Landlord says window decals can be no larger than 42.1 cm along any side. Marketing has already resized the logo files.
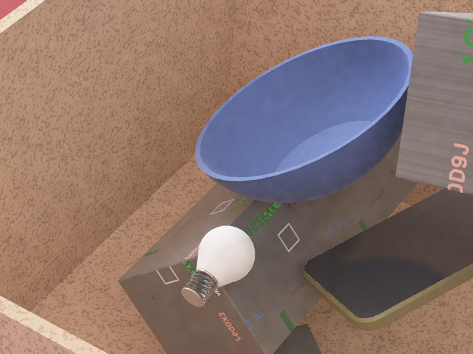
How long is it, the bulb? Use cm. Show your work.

Distance from the camera ~ 73.4 cm
Edges: (186, 282), (249, 238)
Size in the image = sqrt((249 - 186)**2 + (282 - 238)**2) = 77 px
Focal length ~ 1460 px
Actual size = distance from the camera * size in the image / focal length = 73.4 * 77 / 1460 = 3.9 cm
